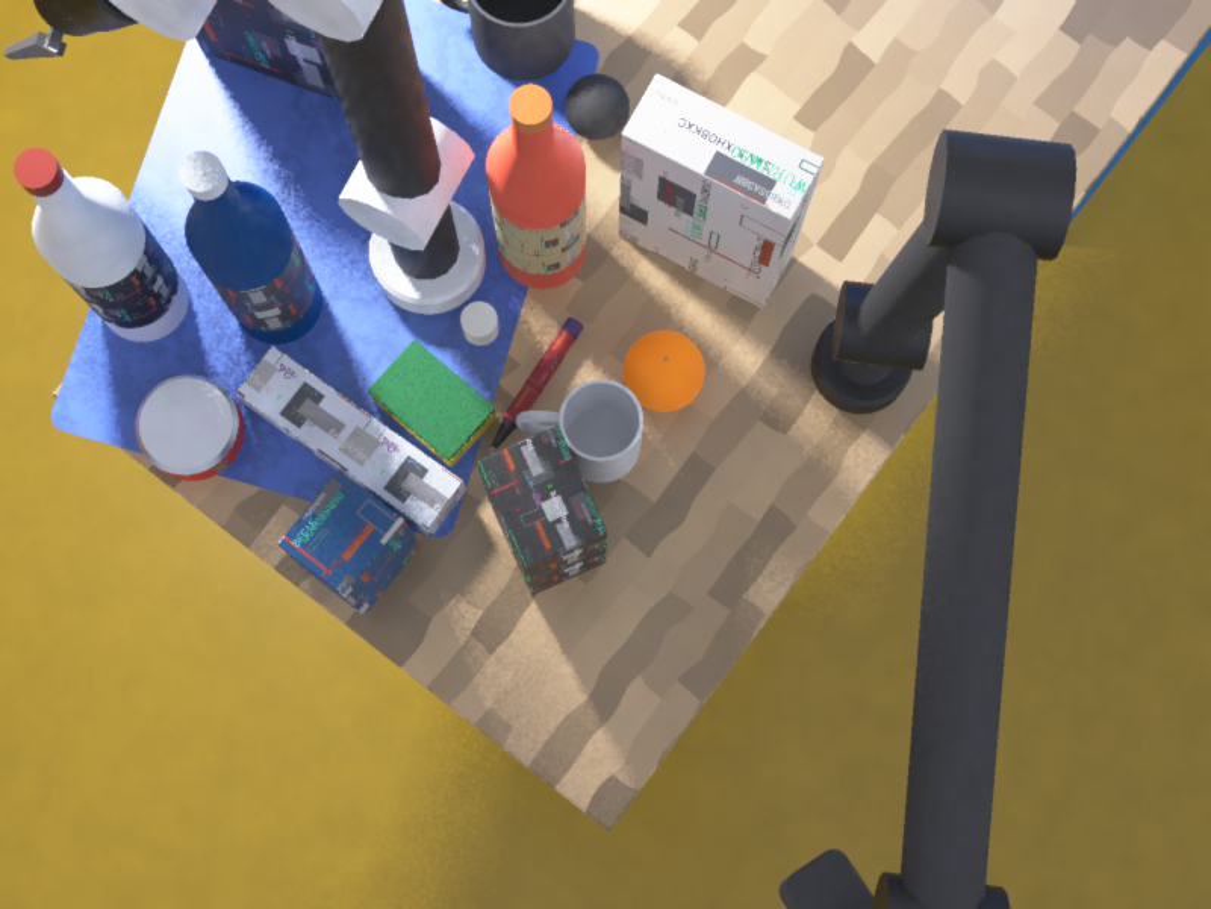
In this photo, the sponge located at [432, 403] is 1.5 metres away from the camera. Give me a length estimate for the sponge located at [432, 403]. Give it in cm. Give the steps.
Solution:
Distance = 150.0 cm (as stated)
Edges: (390, 366), (476, 440)
Apparent size = √((476 − 390)² + (440 − 366)²) = 113 px
Focal length ≈ 1750 px
Real size = distance × apparent size / focal length = 150.0 × 113 / 1750 = 9.7 cm
